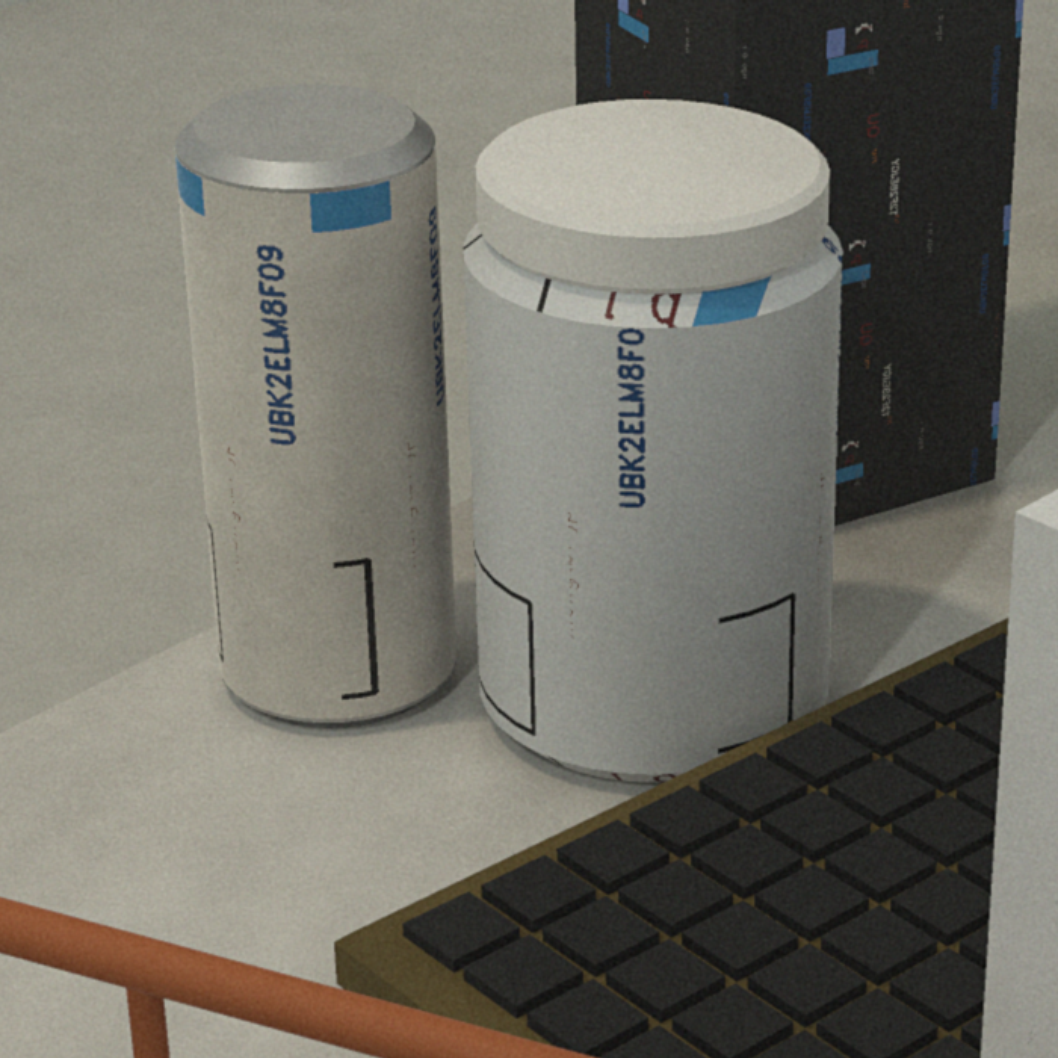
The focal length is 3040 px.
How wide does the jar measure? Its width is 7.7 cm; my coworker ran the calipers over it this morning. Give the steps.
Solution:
Physical span = 7.7 cm, as given
There's nothing to calculate: the width is 7.7 cm.
